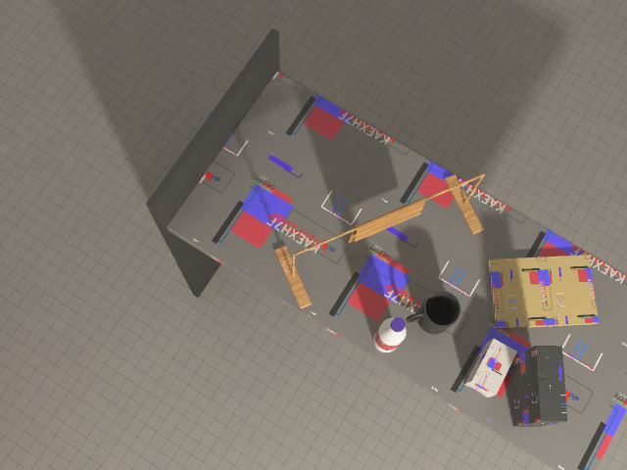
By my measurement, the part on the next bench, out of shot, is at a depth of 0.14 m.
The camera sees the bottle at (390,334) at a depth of 1.84 m.
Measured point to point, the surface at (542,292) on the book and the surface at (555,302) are 0.04 m apart.
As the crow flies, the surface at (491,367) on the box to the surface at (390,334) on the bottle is 0.27 m.
